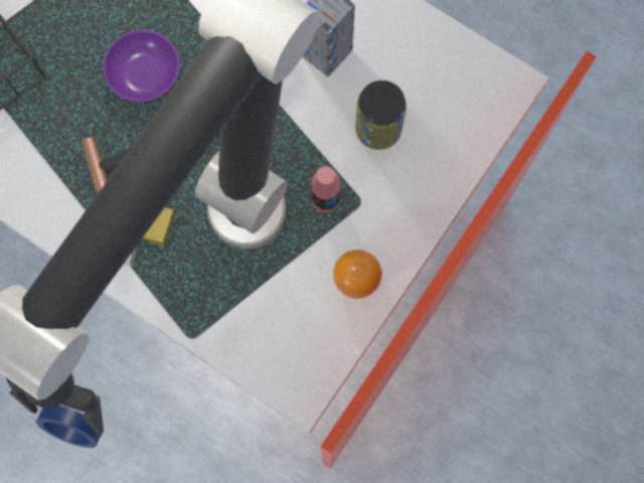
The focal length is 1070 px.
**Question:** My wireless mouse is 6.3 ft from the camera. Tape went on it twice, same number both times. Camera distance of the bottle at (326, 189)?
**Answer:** 5.8 ft

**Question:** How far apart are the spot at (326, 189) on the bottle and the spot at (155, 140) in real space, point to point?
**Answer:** 1.6 ft

